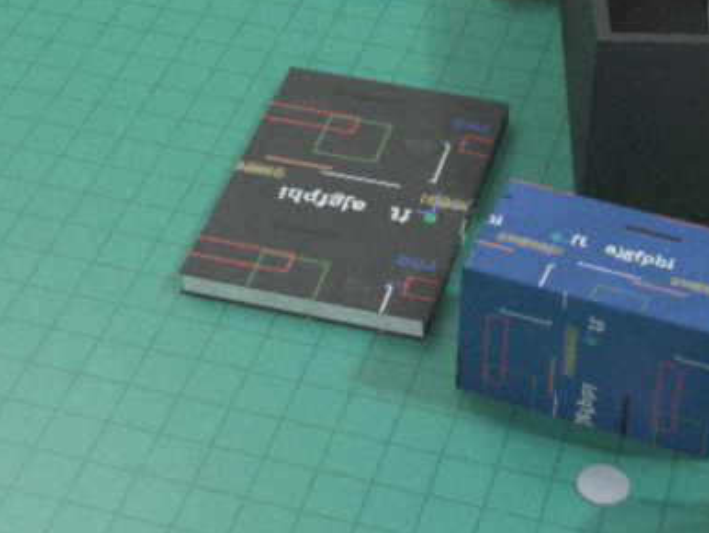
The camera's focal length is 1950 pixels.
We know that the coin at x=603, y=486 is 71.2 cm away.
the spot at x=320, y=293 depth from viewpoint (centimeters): 77.6
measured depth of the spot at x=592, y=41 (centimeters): 77.4
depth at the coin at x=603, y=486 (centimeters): 71.2
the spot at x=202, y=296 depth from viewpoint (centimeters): 79
